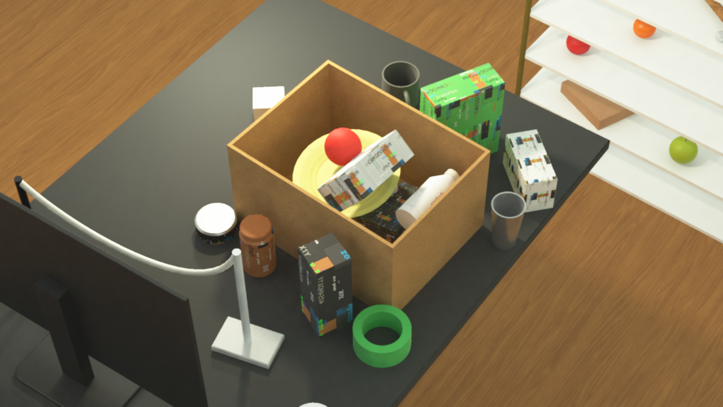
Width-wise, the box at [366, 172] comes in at 0.07 m.
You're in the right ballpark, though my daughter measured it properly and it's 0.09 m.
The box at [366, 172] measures 0.09 m across.
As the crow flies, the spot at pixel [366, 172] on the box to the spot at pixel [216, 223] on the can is 0.5 m.
